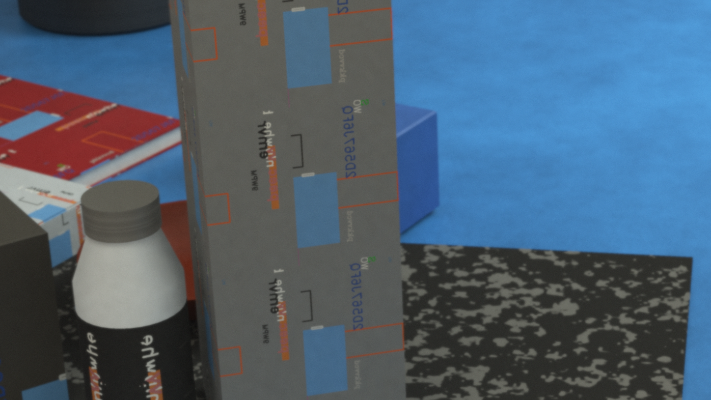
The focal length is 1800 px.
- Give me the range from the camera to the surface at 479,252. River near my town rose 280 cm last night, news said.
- 89.1 cm.
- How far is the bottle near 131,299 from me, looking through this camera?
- 68.6 cm.
